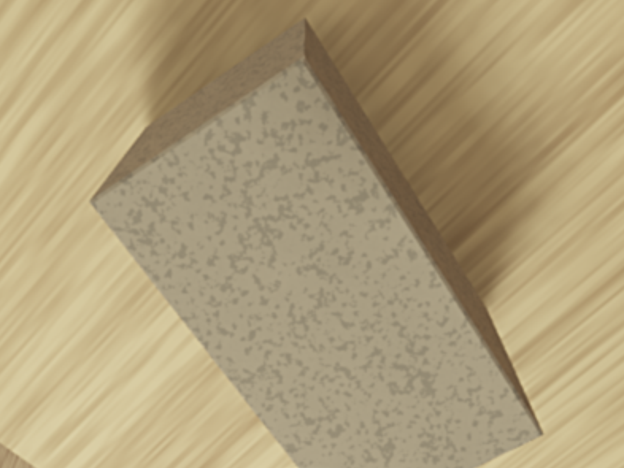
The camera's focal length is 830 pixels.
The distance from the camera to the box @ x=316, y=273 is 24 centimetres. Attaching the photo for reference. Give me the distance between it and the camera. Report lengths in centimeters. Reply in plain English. 24 centimetres.
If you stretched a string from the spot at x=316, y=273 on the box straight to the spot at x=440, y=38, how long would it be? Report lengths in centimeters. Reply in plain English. Straight line: 11.6 centimetres.
